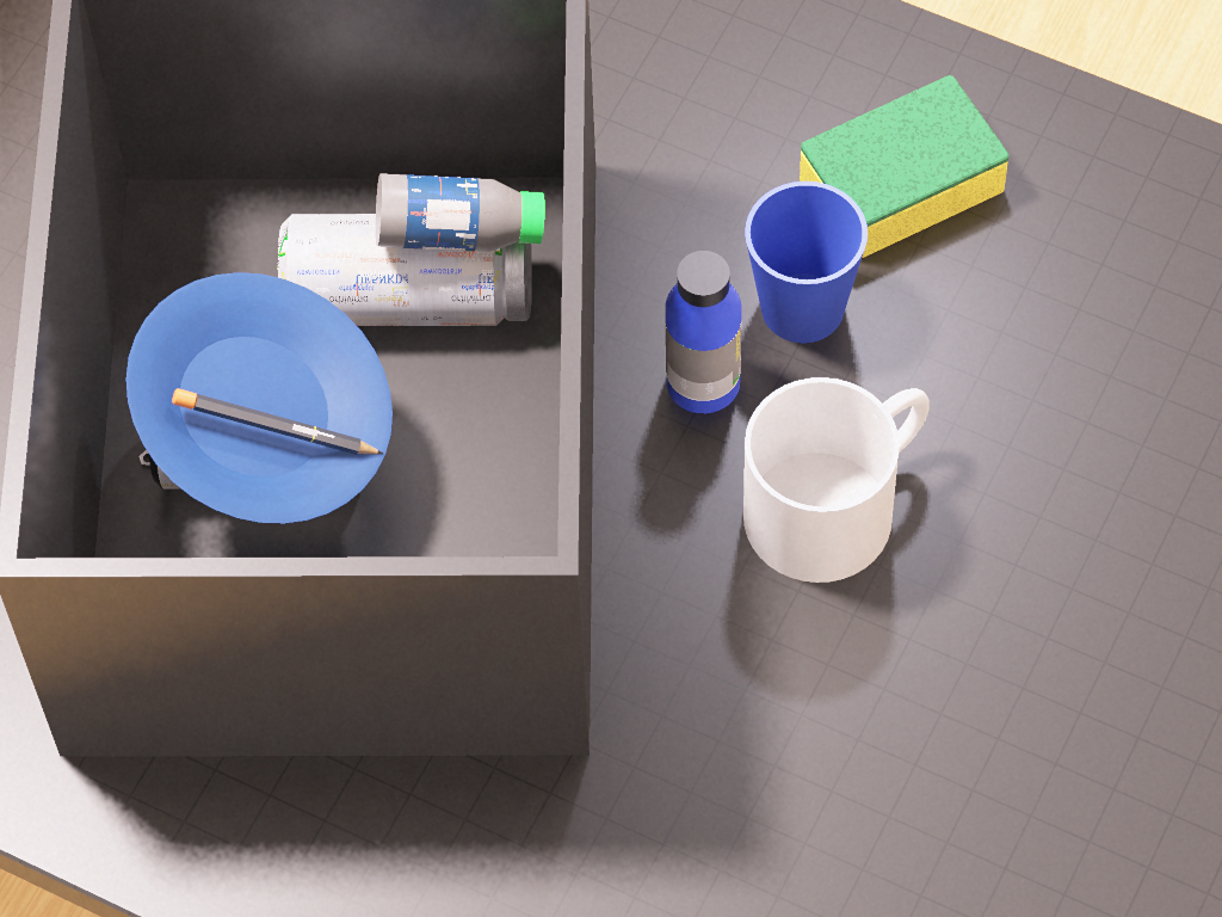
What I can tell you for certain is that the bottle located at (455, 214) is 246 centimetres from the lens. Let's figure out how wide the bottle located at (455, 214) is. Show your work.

Distance ~ 246.0 cm (from the question)
Endpoints: (458, 249), (462, 178)
Span in pixels = sqrt((462 - 458)**2 + (249 - 178)**2) = 71 px
Focal length ~ 3610 px
True span = distance * span in pixels / focal length = 246.0 * 71 / 3610 = 4.8 cm
